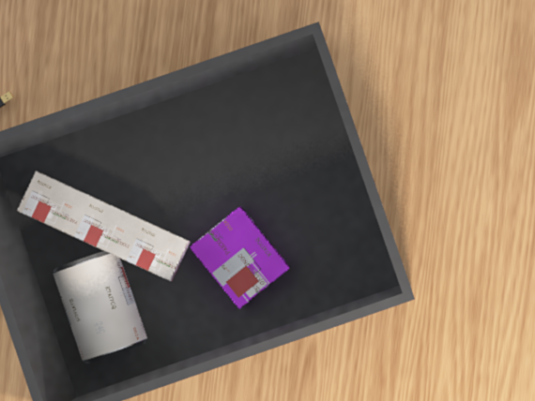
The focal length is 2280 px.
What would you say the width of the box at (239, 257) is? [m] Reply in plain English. It measures about 0.07 m.
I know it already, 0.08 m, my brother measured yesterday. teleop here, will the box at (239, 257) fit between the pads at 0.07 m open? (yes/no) no
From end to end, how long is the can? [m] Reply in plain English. 0.12 m end to end.
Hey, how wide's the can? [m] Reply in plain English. 0.08 m wide.
